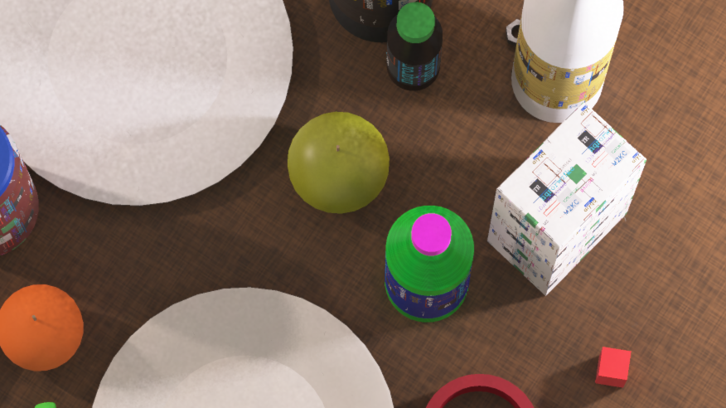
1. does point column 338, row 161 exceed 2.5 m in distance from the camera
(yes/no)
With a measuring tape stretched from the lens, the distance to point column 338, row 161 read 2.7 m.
yes
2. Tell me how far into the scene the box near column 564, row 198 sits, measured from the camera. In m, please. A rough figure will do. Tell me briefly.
The depth of the box near column 564, row 198 is 2.6 m.
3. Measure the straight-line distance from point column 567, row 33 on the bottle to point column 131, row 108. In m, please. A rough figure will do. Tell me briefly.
From point column 567, row 33 on the bottle to point column 131, row 108 it is 0.5 m.
